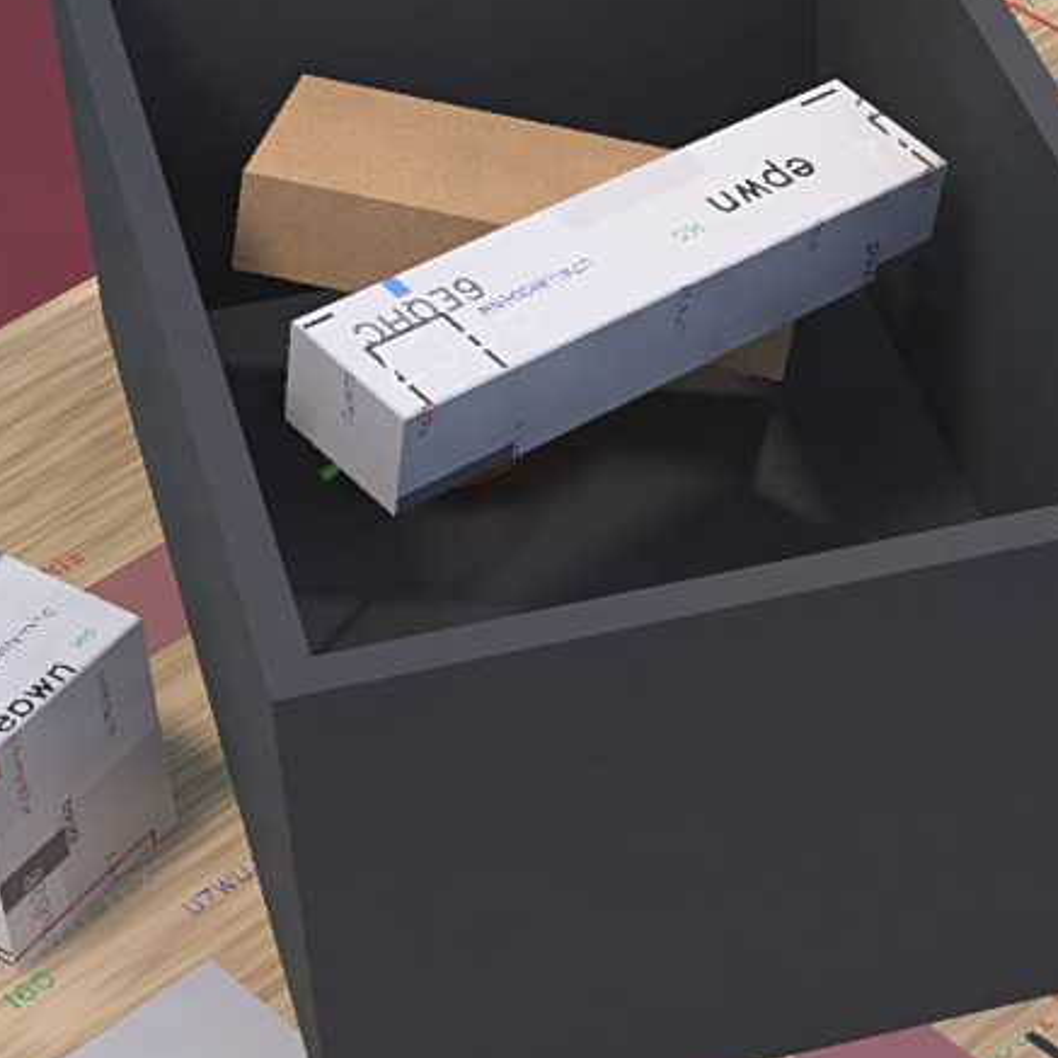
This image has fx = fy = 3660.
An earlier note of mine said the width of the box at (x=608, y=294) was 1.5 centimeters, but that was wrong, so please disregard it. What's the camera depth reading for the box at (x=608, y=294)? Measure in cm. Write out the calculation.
Real span ≈ 5.8 cm
Endpoints: (572, 196), (659, 383)
Span in the image = √((659 - 572)² + (383 - 196)²) = 206 px
Distance = focal length × real span / span in the image = 3660 × 5.8 / 206 = 103.0 cm
